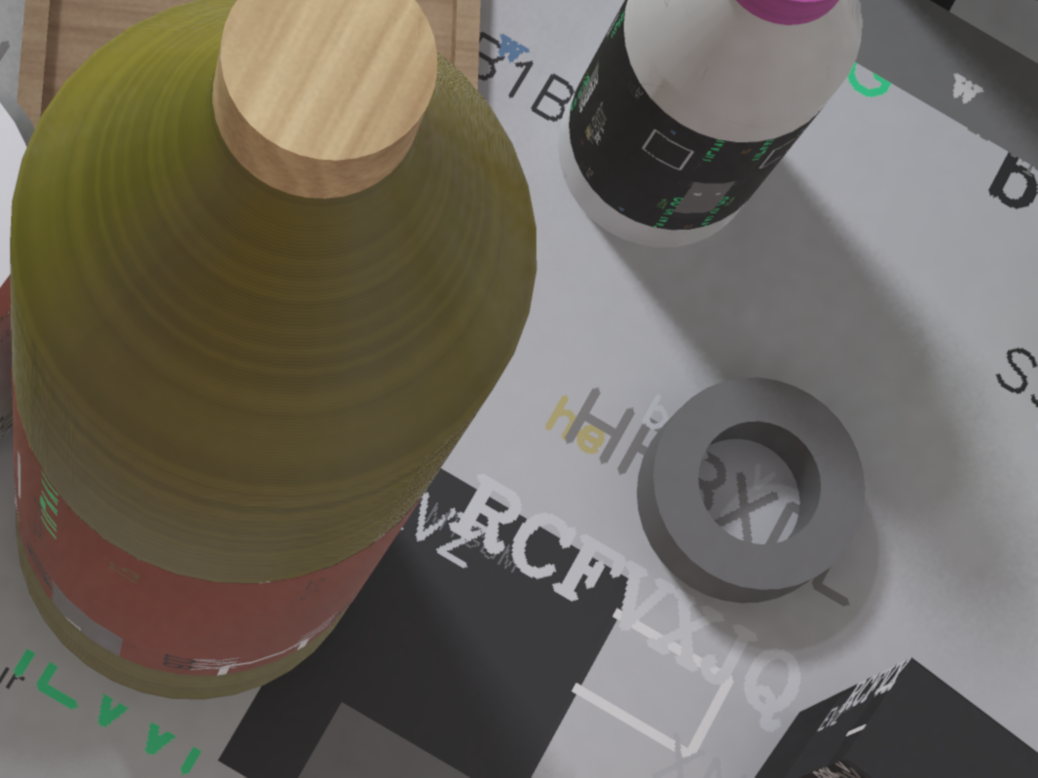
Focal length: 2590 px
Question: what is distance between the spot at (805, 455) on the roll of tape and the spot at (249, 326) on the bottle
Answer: ~0.302 m

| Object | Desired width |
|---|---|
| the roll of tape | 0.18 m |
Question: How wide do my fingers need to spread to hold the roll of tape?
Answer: ~0.058 m

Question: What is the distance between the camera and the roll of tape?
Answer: ~0.666 m

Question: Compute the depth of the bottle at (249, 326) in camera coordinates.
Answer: ~0.392 m

